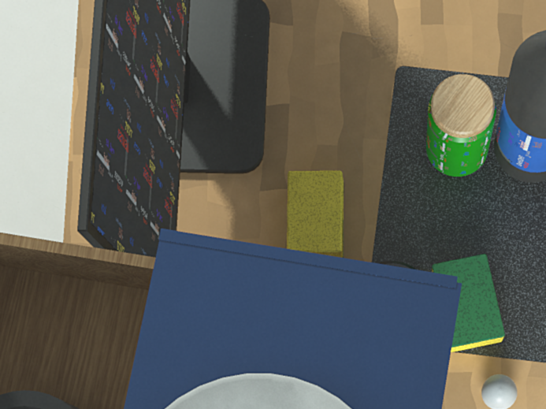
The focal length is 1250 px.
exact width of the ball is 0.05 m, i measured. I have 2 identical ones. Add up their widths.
0.1 m
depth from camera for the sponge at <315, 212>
Around 1.81 m
